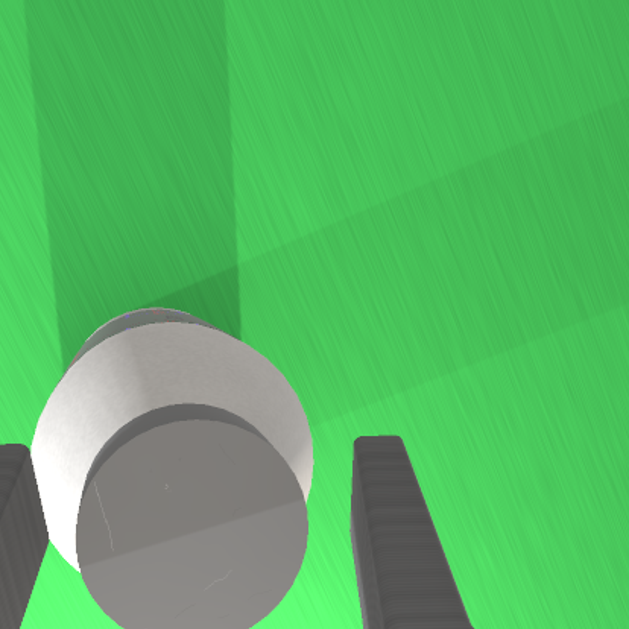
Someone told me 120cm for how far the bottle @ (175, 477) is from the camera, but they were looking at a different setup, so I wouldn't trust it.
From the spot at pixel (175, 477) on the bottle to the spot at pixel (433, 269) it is 14.9cm.
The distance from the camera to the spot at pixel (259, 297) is 21.9cm.
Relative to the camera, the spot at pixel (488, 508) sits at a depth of 24cm.
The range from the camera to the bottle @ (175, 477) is 9.6cm.
